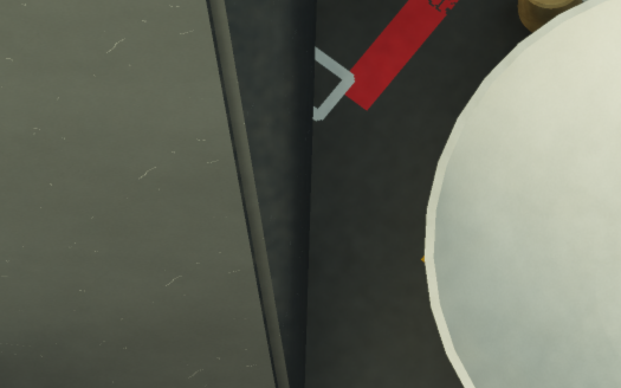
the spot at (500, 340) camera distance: 1370mm
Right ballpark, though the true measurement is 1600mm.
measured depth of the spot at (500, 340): 1600mm
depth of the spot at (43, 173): 1269mm
